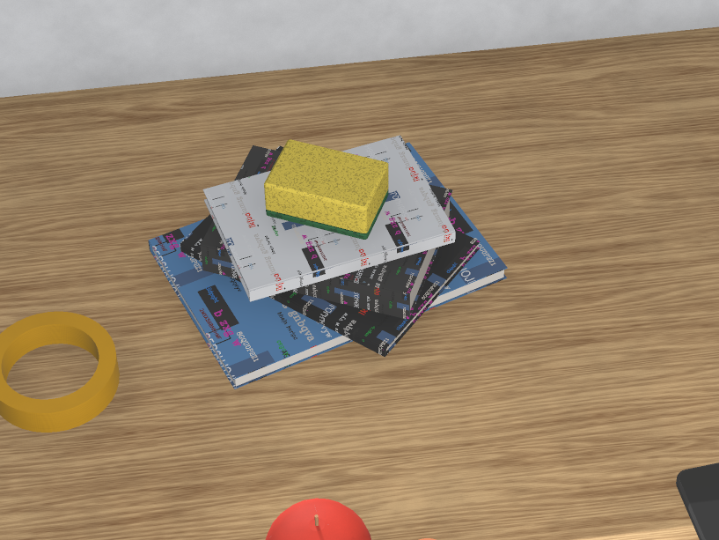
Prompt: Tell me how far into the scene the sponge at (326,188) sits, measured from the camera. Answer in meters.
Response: approximately 1.46 metres

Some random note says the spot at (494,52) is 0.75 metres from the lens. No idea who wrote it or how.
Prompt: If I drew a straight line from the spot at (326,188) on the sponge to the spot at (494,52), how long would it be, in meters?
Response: approximately 0.33 metres

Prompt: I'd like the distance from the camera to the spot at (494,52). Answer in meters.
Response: approximately 1.72 metres

